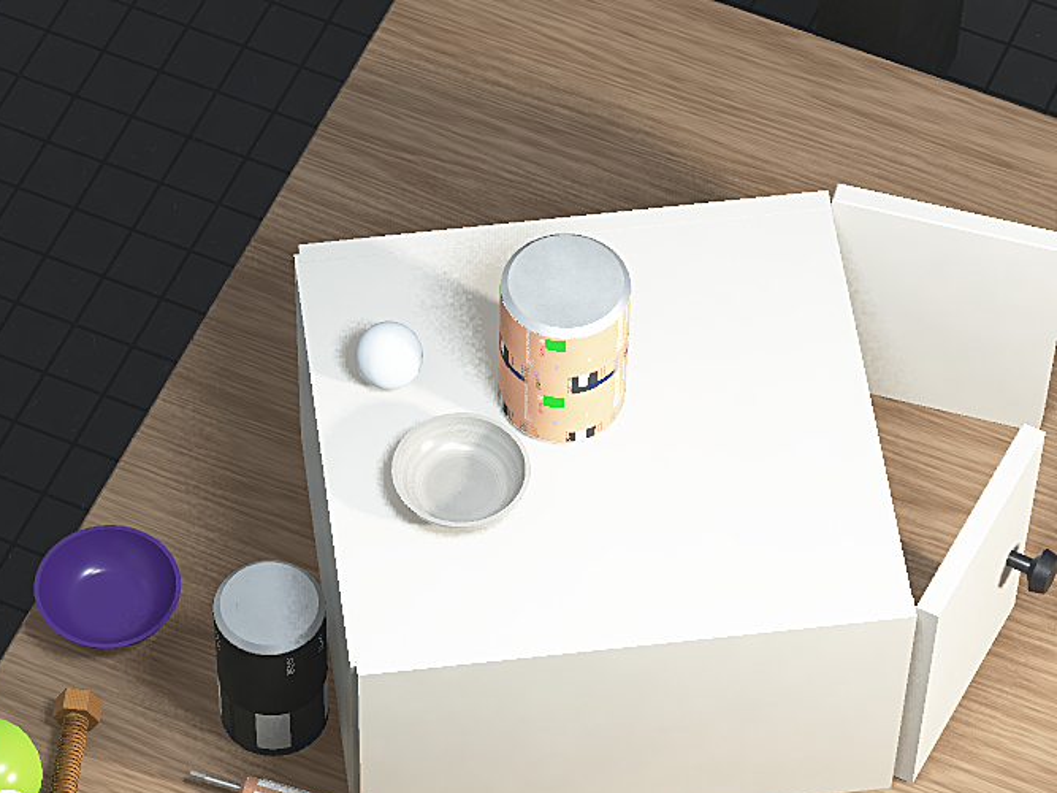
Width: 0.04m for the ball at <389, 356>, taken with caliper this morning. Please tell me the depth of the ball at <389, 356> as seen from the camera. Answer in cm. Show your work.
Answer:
Real size ≈ 4.0 cm, as given
Opposite edges: (355, 356), (422, 356)
Apparent size = 422 - 355 = 67 px
Focal length ≈ 5000 px
Distance = focal length · real size / apparent size = 5000 · 4.0 / 67 = 298.5 cm
